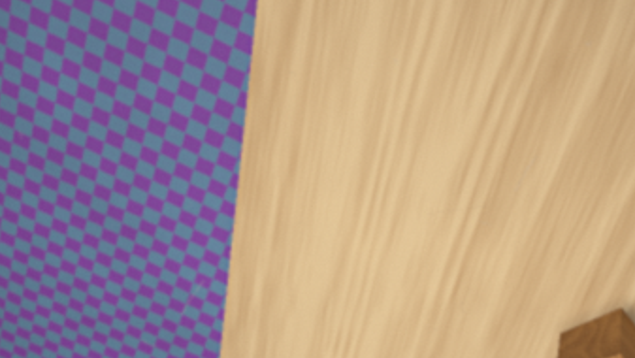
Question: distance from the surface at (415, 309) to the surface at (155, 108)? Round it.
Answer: approx. 0.16 m

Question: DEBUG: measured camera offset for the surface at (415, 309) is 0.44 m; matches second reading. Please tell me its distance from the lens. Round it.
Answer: 0.44 m

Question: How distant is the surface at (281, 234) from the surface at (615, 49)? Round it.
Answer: approx. 0.19 m

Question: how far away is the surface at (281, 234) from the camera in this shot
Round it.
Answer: approx. 0.44 m

